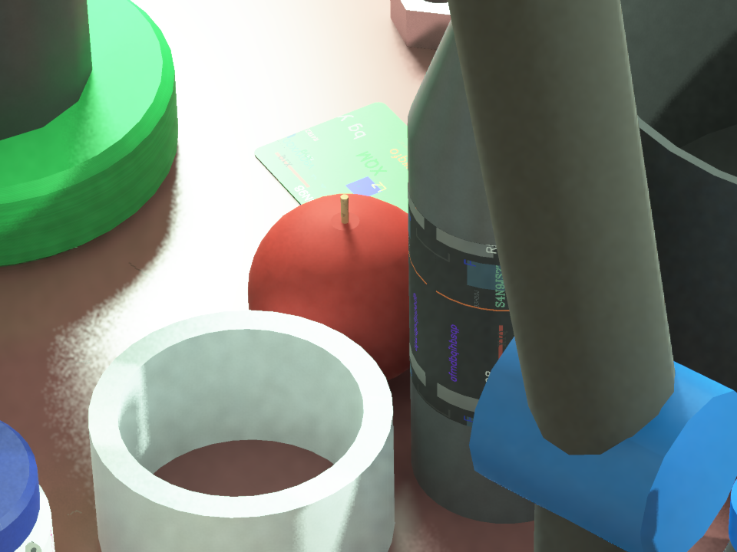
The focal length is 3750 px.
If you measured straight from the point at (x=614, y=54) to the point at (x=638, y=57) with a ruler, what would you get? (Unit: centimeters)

36 centimetres.

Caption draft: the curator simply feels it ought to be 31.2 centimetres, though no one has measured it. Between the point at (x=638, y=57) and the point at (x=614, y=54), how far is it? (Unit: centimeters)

36 centimetres.

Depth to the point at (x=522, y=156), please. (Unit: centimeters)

92.9 centimetres.

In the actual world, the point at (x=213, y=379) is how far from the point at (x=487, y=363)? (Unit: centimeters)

10.2 centimetres.

